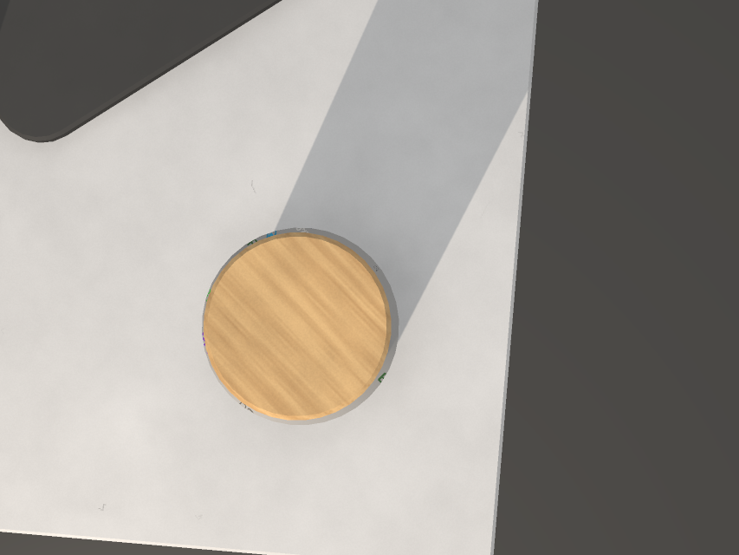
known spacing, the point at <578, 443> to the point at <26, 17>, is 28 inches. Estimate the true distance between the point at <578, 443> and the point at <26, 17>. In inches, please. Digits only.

28

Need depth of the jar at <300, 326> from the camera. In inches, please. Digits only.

15.9

